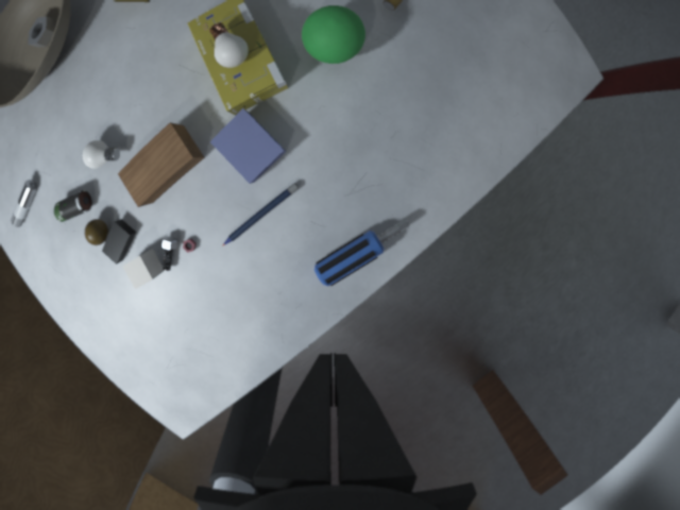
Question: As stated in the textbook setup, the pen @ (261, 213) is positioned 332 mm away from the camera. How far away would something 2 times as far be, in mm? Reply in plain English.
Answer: That comes to 664 mm.

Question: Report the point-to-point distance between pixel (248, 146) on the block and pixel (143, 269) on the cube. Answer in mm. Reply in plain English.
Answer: 187 mm

